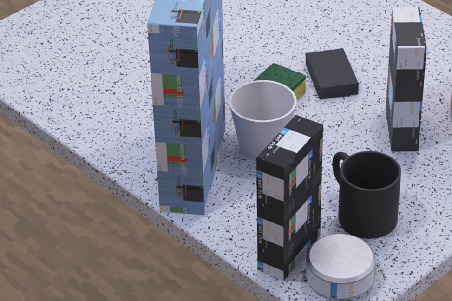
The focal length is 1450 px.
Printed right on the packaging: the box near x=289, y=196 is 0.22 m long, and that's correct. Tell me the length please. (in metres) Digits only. 0.22
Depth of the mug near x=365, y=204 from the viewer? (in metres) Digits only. 2
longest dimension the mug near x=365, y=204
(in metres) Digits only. 0.12
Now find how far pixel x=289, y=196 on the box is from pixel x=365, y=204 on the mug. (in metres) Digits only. 0.15
